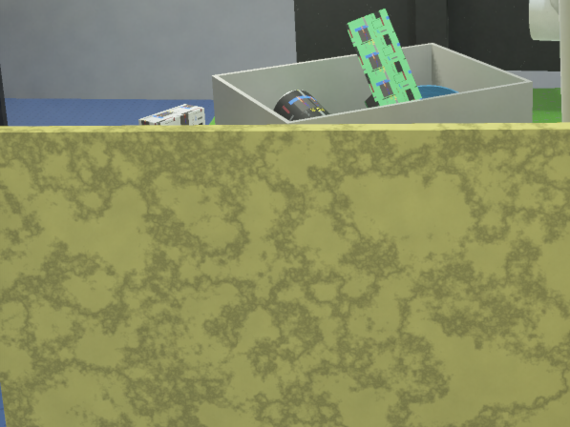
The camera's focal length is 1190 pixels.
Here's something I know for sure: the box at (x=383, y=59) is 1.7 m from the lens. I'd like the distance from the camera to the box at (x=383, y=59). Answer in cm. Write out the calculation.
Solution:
Distance = 170.0 cm (from the question)
So the depth is 170.0 cm.
